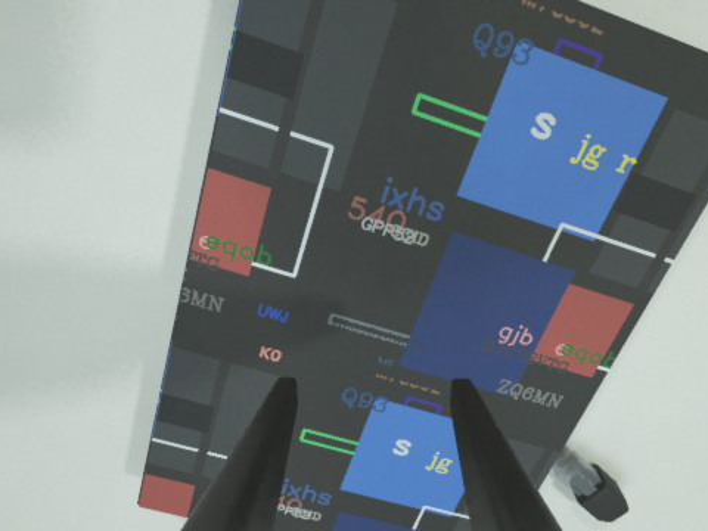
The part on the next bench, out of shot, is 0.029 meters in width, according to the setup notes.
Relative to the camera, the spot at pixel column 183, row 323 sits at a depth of 0.167 meters.
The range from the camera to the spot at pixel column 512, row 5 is 0.126 meters.
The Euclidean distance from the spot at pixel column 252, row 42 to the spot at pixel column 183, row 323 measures 0.089 meters.
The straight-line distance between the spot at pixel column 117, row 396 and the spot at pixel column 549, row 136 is 0.185 meters.
